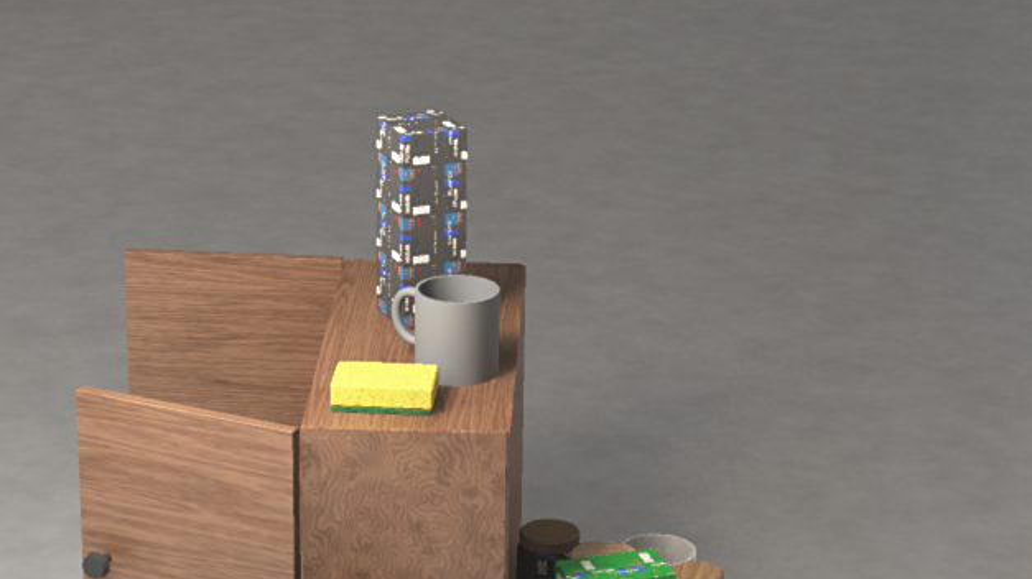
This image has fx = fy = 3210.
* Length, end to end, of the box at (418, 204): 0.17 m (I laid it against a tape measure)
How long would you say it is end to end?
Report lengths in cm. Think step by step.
Physical span = 17.0 cm (given)
There's nothing to calculate: the length is 17.0 cm.
